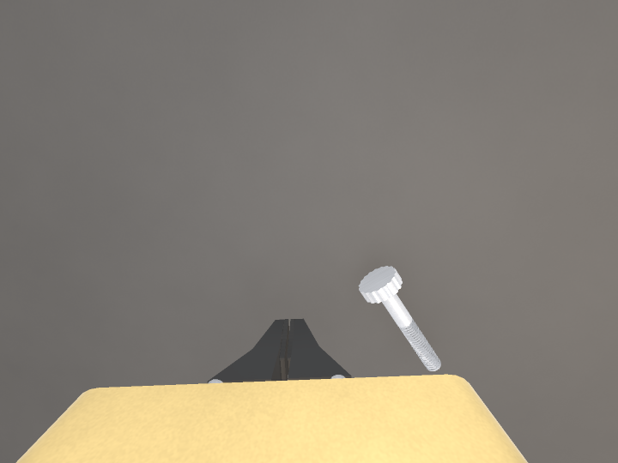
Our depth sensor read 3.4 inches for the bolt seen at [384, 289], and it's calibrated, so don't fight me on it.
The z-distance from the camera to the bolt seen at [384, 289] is 3.4 inches.
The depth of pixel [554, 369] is 4.2 inches.
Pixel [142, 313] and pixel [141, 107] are 3.2 inches apart.
